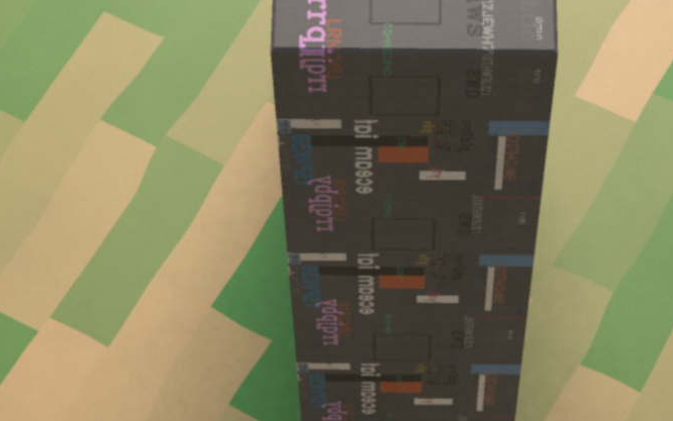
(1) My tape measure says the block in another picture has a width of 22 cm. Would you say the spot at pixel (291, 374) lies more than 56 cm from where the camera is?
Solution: yes
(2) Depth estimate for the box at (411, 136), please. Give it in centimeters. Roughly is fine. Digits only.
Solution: 51
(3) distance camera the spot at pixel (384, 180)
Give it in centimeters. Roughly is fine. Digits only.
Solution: 52
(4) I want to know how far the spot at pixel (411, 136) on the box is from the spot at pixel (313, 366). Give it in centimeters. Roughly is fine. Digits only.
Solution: 12
